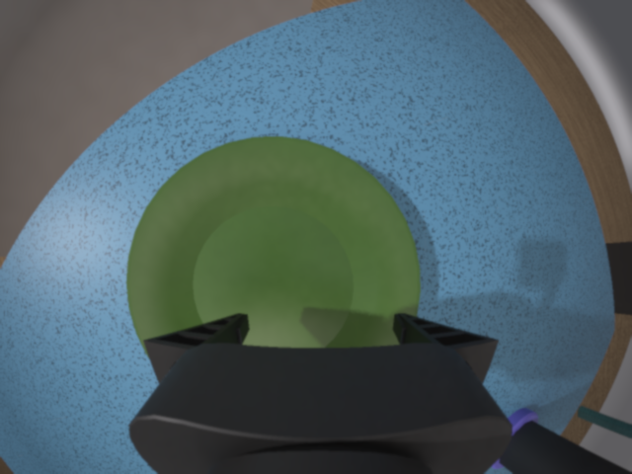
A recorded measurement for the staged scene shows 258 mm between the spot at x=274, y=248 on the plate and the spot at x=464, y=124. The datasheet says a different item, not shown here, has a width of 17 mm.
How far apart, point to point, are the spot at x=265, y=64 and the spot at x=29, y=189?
~815 mm.

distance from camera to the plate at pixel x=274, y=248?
~202 mm.

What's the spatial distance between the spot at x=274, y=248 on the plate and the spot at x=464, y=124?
258 mm.

